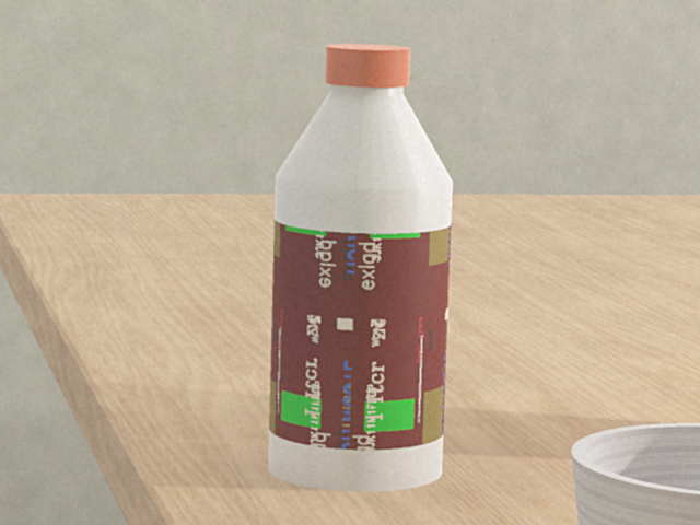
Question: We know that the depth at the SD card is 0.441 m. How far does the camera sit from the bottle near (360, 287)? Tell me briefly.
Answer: I'd say 0.808 m.

